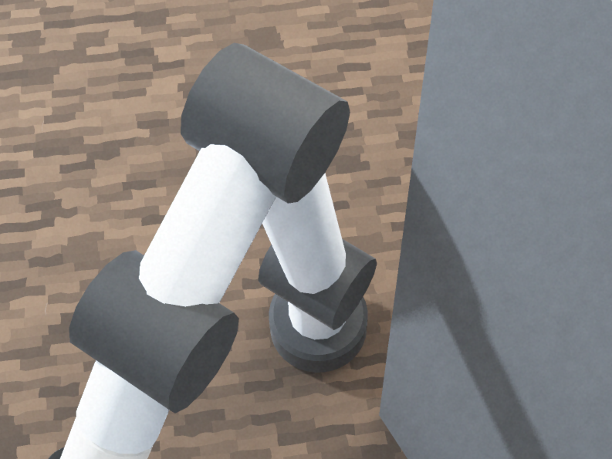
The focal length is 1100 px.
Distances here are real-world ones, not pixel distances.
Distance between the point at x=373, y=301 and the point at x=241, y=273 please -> 12.3 cm.
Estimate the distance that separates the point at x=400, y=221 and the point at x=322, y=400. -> 18.9 cm.
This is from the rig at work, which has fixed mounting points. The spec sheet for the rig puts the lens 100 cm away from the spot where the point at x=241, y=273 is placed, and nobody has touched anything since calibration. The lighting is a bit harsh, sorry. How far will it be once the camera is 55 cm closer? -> 45 cm.
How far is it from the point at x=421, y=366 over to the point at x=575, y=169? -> 34.6 cm.
